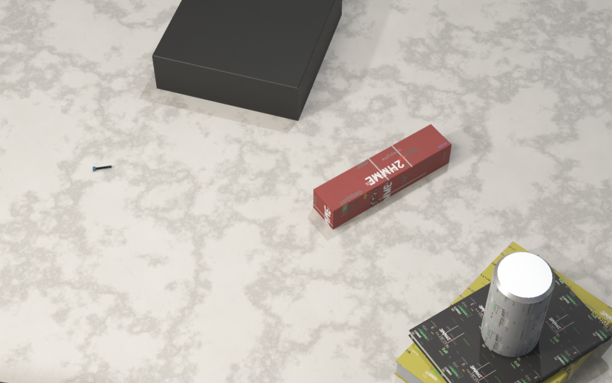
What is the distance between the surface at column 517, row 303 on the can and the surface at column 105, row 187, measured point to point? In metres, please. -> 0.58 meters.
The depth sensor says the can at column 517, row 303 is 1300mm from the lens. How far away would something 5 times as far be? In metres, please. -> 6.5 meters.
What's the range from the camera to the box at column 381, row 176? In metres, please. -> 1.56 meters.
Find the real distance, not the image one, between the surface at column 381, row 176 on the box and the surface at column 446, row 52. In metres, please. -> 0.29 meters.
